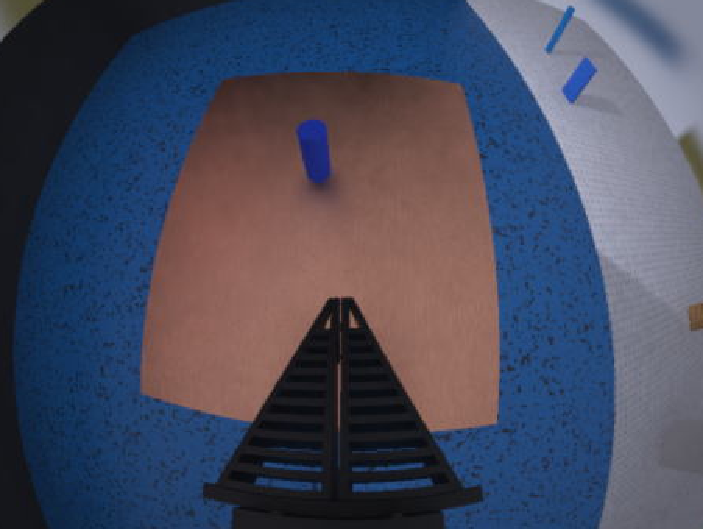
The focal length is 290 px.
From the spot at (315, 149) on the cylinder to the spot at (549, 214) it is 13.3 inches.
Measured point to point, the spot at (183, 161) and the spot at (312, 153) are 9.2 inches apart.
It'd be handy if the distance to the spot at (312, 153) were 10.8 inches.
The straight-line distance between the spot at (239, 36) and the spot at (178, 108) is 9.8 inches.
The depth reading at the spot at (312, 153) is 11.6 inches.
